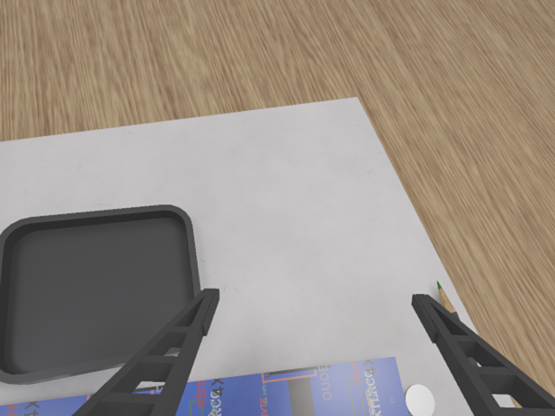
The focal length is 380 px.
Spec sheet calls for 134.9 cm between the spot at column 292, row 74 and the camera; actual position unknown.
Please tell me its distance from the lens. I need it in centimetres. Relative to the camera, the spot at column 292, row 74 sits at a depth of 121.8 cm.
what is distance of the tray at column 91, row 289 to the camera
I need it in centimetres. The depth at the tray at column 91, row 289 is 22.2 cm.
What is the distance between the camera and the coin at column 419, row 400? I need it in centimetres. Measured from the camera, the coin at column 419, row 400 is 23.2 cm away.
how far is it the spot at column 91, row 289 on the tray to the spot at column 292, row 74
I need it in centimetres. The direct distance between the spot at column 91, row 289 on the tray and the spot at column 292, row 74 works out to 111.6 cm.
